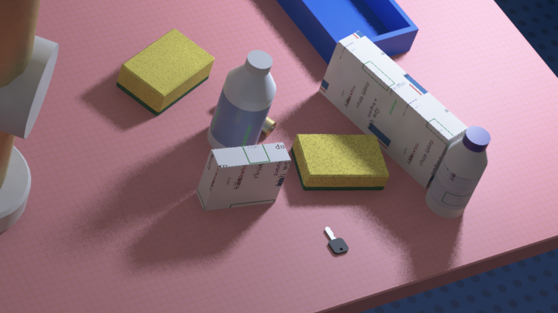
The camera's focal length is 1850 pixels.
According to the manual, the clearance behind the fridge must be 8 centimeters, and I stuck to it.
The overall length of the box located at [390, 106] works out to 19 centimeters.
